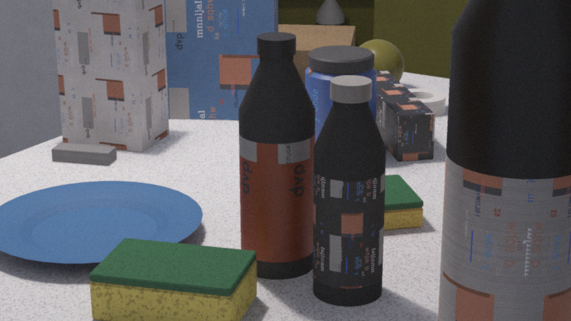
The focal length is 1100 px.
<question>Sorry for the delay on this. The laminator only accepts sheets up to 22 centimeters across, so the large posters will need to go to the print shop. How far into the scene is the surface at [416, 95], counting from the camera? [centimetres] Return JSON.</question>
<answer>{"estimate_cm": 132.3}</answer>
